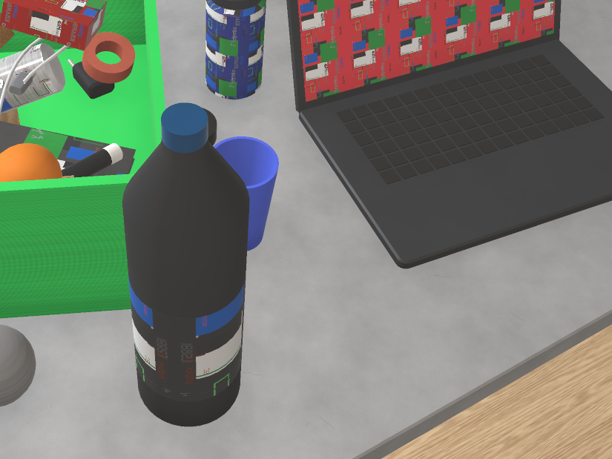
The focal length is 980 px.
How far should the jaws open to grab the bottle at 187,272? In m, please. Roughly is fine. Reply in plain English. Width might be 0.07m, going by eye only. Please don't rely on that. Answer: Edge to edge, the bottle at 187,272 spans 0.08m.
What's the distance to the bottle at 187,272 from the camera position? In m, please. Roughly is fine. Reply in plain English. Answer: The z-distance from the camera to the bottle at 187,272 is 0.66m.
